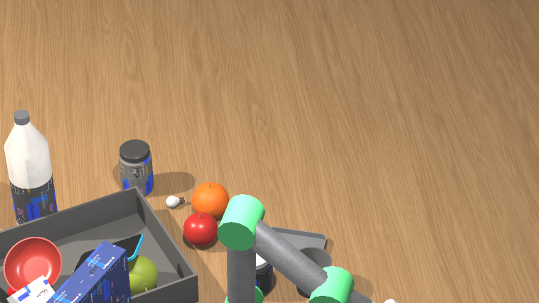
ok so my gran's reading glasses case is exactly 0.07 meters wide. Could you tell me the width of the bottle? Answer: 0.08 meters.
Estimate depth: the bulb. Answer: 2.89 meters.
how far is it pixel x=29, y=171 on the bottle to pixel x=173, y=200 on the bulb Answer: 0.35 meters.
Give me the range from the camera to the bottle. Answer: 2.7 meters.
